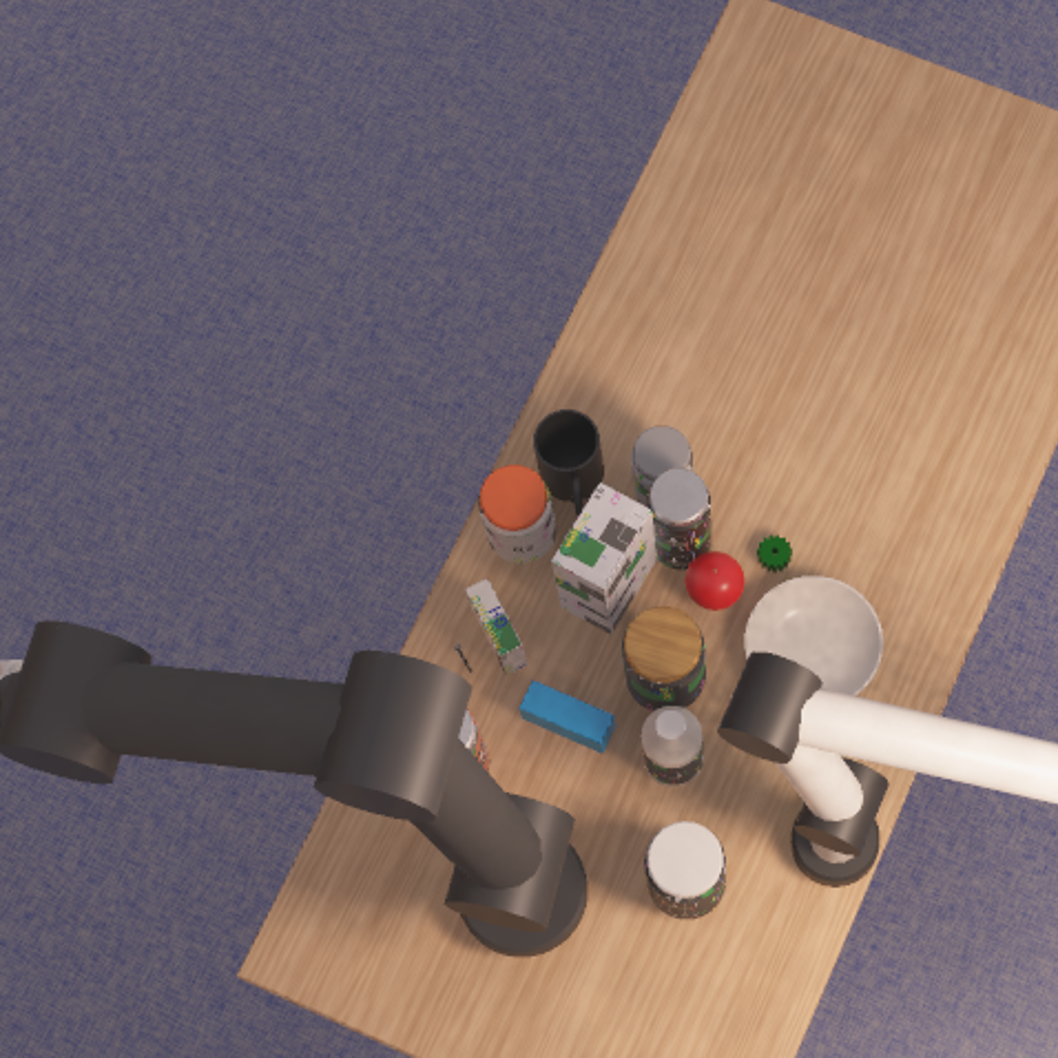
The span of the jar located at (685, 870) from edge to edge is 0.08 metres.
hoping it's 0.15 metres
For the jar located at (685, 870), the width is 0.08 metres.
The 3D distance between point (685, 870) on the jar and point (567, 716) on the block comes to 0.23 metres.
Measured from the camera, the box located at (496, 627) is 2.58 metres away.
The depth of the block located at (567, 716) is 2.58 metres.
